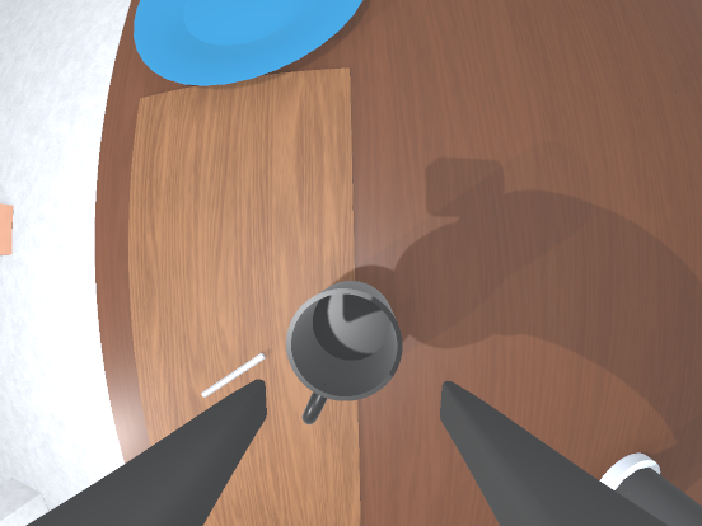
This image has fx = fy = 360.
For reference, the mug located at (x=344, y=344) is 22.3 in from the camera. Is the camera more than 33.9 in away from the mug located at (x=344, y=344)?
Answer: Nope.
